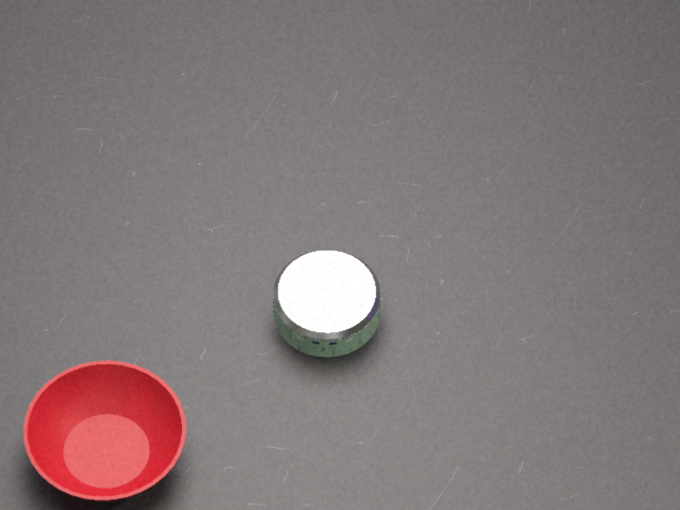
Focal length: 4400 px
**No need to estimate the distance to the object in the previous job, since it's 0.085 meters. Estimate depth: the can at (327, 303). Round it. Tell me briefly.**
The can at (327, 303) has a depth from the camera of 3.5 meters.

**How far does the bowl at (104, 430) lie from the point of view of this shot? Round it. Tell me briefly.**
The camera sees the bowl at (104, 430) at a depth of 3.4 meters.

